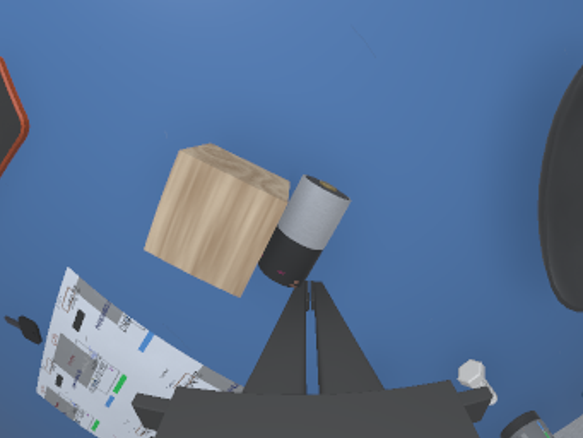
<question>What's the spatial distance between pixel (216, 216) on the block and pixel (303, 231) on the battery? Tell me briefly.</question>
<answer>Somewhere around 41 millimetres.</answer>
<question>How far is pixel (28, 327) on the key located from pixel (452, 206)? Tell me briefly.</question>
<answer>The distance is about 337 millimetres.</answer>
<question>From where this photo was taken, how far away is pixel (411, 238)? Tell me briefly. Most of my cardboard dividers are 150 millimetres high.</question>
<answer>About 168 millimetres.</answer>
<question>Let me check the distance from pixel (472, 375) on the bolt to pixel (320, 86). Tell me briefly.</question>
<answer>Approximately 218 millimetres.</answer>
